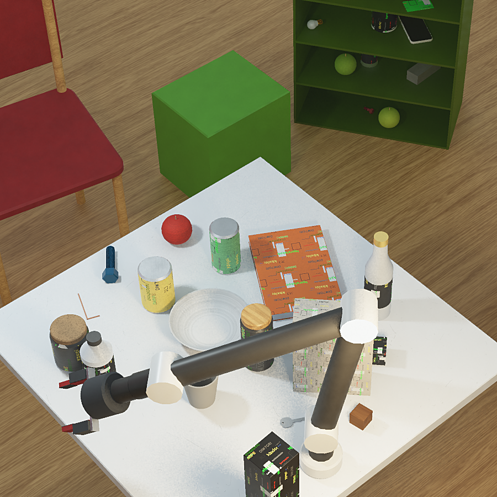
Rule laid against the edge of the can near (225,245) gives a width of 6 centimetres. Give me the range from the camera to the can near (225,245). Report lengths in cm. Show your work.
True span ≈ 6.0 cm, as given
Edges: (210, 246), (239, 245)
Span in the image = √((239 - 210)² + (246 - 245)²) = 29 px
Focal length ≈ 1310 px
Depth = focal length × true span / span in the image = 1310 × 6.0 / 29 = 271.0 cm
